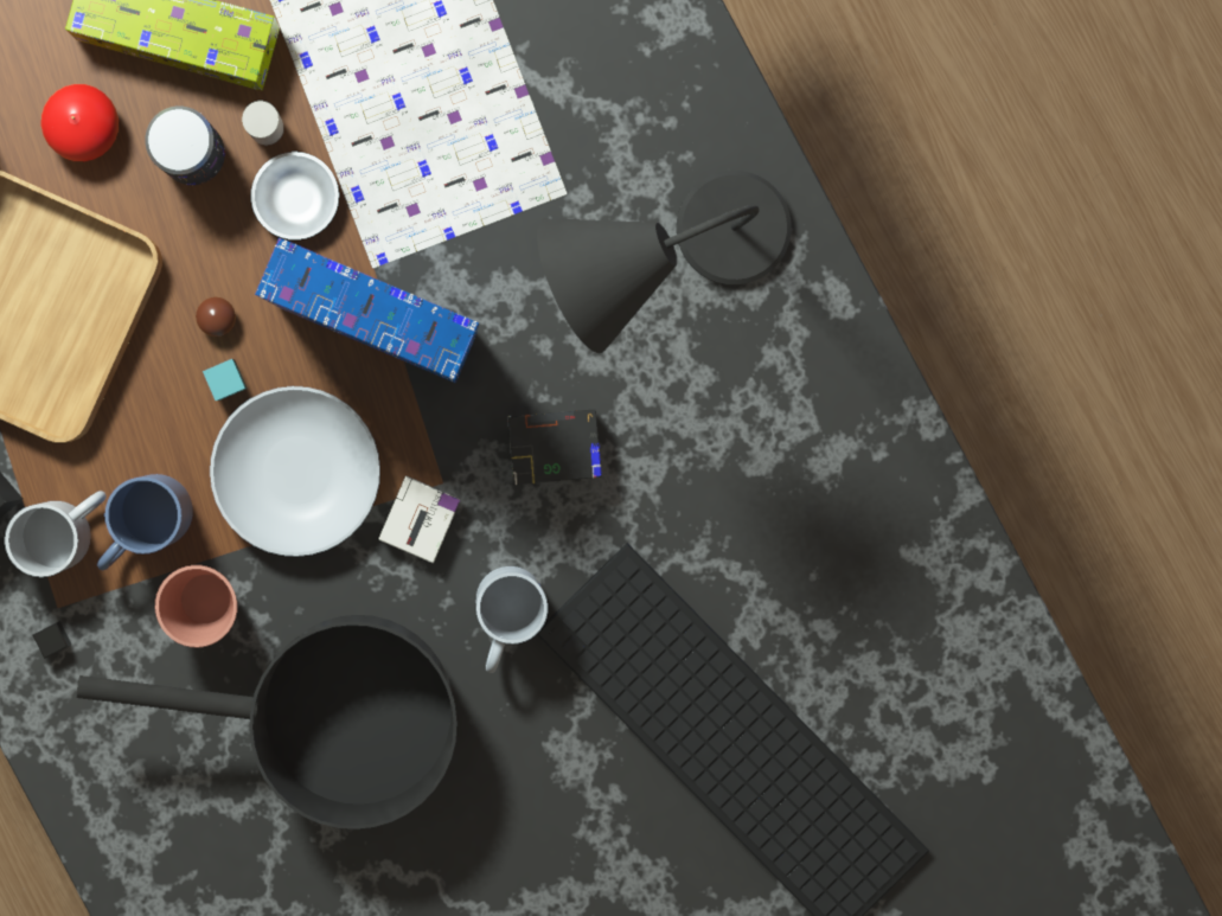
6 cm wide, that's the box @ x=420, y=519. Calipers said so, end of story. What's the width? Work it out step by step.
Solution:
True span = 6.0 cm (as stated)
There's nothing to calculate: the width is 6.0 cm.
